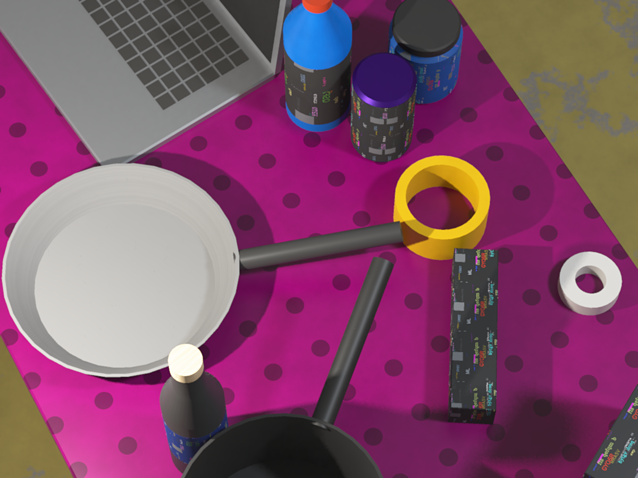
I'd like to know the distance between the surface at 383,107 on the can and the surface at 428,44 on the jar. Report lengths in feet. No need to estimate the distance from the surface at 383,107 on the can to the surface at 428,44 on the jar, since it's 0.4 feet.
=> 0.4
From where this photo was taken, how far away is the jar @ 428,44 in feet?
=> 8
